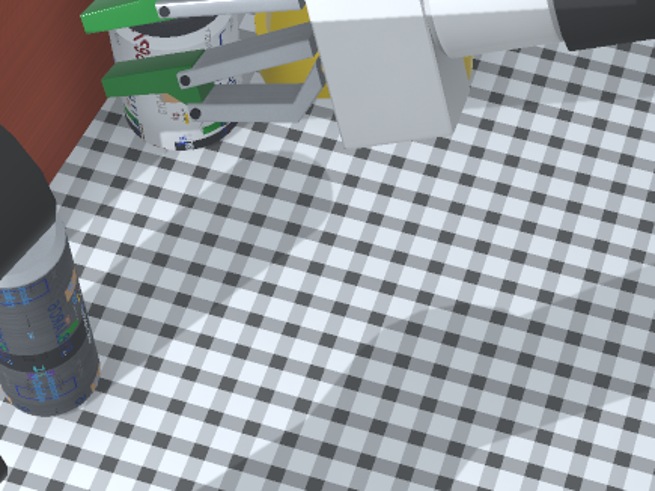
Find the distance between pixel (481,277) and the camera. 0.942 m or so.
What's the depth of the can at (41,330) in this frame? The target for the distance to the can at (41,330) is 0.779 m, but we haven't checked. Approximately 0.825 m.
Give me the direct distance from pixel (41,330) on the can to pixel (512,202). They're about 0.291 m apart.
